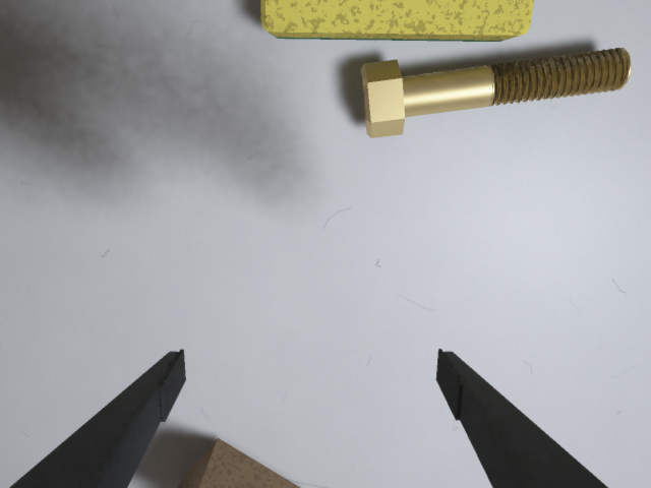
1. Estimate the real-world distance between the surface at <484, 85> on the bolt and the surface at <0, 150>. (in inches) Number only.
8.3
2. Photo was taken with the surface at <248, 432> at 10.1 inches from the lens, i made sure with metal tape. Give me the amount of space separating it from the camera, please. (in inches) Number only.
10.1
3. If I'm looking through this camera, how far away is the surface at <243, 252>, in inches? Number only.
8.8
